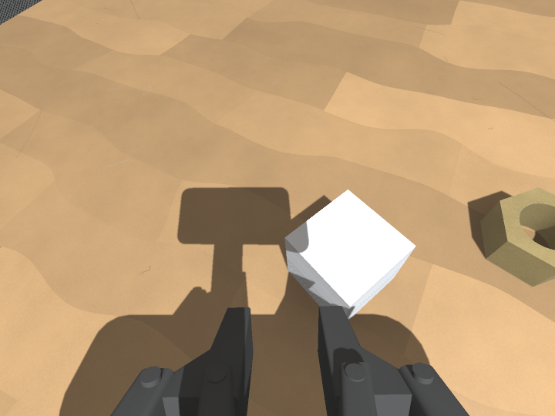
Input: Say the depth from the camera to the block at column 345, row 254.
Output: 0.126 m
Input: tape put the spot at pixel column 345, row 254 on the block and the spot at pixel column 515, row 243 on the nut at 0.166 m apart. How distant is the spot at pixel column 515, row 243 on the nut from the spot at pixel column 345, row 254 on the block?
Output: 0.166 m
